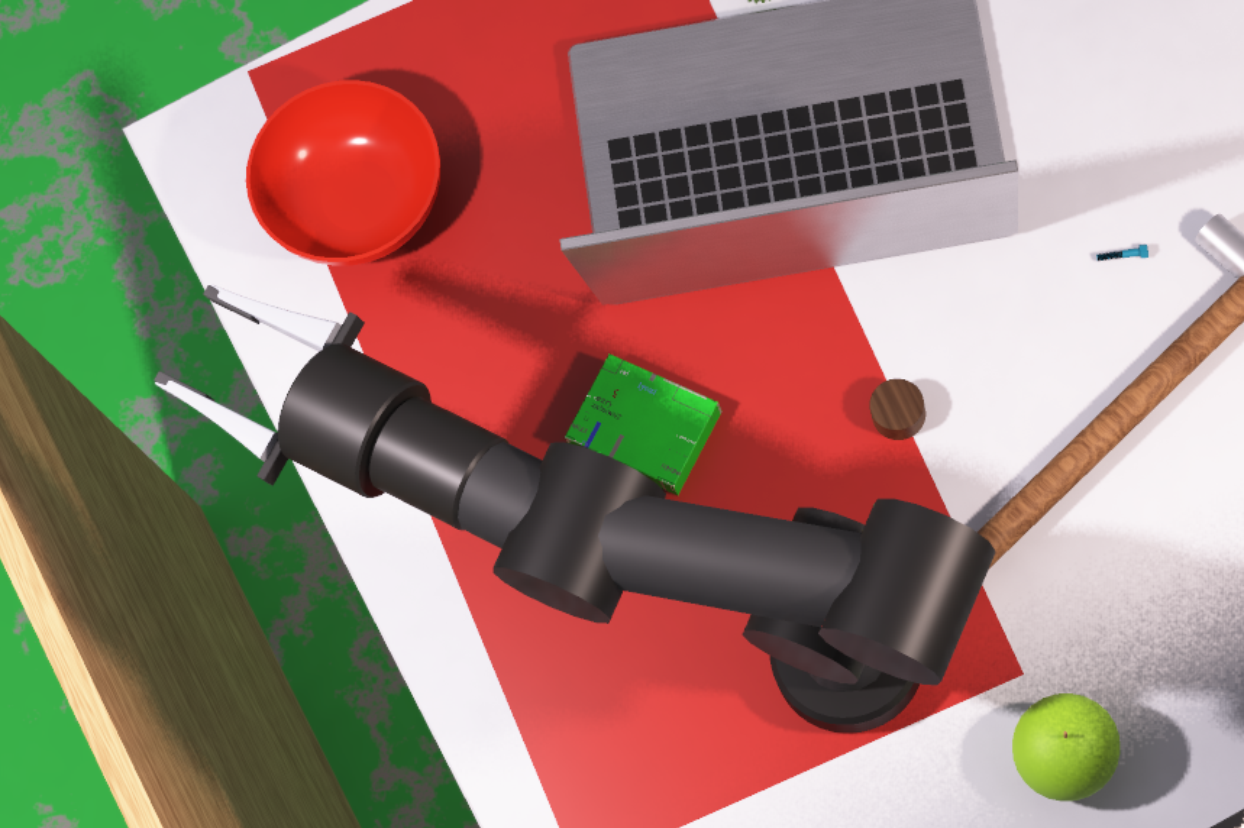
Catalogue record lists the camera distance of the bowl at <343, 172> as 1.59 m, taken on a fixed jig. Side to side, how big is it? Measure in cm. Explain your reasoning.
Depth ~ 159.0 cm (your figure)
Opposite edges: (246, 172), (439, 172)
Size in the image = 439 - 246 = 193 px
Focal length ~ 2840 px
True size = depth * size in the image / focal length = 159.0 * 193 / 2840 = 10.8 cm
